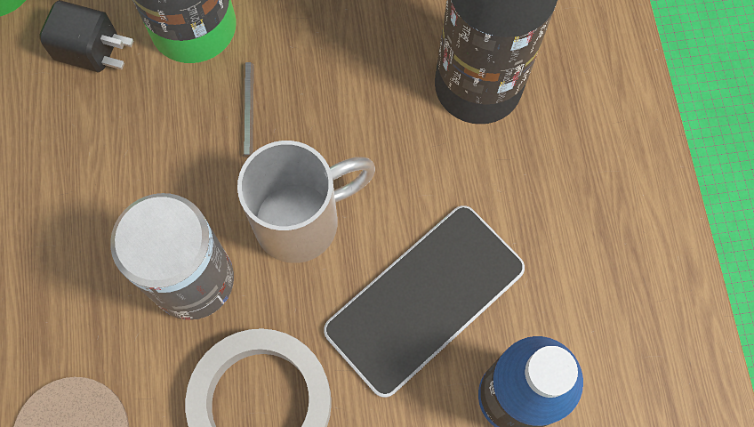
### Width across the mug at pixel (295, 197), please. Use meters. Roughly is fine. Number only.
0.08

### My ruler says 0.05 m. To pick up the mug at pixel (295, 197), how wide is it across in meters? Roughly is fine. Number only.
0.05

